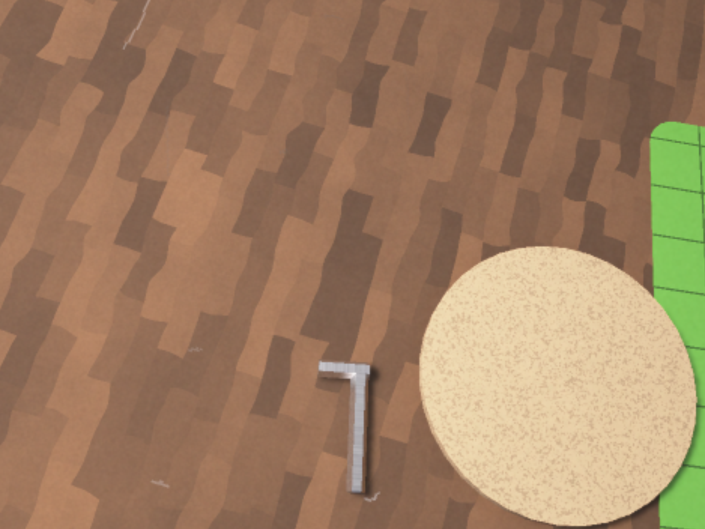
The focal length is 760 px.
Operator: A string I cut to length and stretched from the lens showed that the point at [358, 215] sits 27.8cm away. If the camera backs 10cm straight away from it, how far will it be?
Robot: 37.8cm
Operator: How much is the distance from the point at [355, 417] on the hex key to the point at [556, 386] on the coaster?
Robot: 7.1cm
